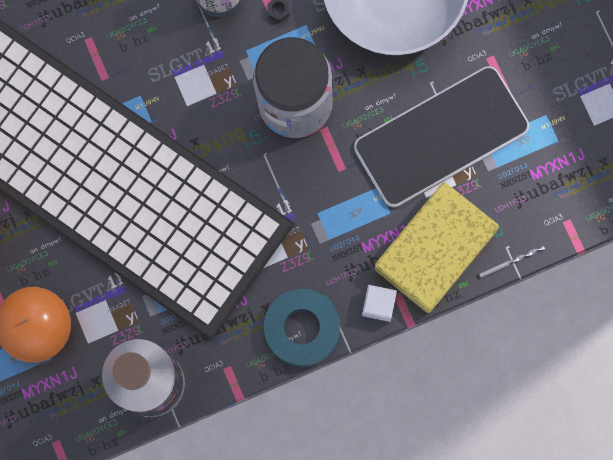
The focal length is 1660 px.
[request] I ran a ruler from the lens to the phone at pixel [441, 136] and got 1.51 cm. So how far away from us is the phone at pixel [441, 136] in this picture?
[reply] It looks closer to 1.51 meters, so I'd double-check that 1.51 cm.
